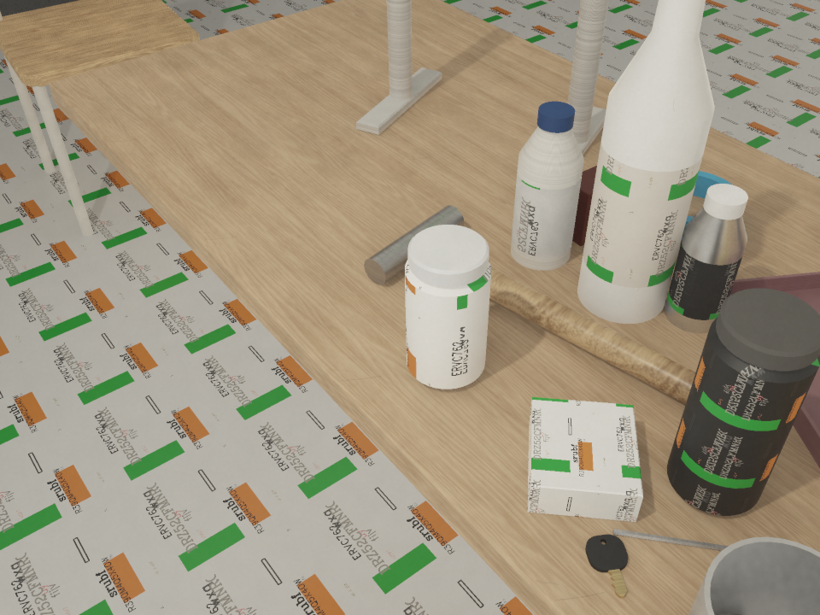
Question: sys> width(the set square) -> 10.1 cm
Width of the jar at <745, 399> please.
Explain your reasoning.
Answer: Distance ≈ 49.1 cm
Opposite edges: (694, 378), (792, 423)
Size in pixels = √((792 - 694)² + (423 - 378)²) = 108 px
Focal length ≈ 820 px
True size = distance · size in pixels / focal length = 49.1 · 108 / 820 = 6.5 cm
